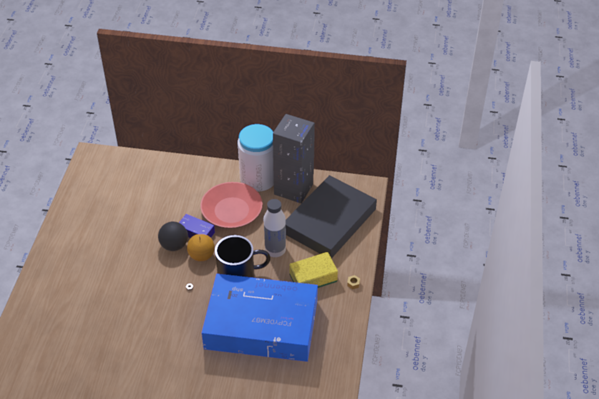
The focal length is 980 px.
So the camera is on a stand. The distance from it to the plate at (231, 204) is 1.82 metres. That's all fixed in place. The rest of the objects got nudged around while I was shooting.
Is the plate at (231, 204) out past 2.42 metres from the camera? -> nope
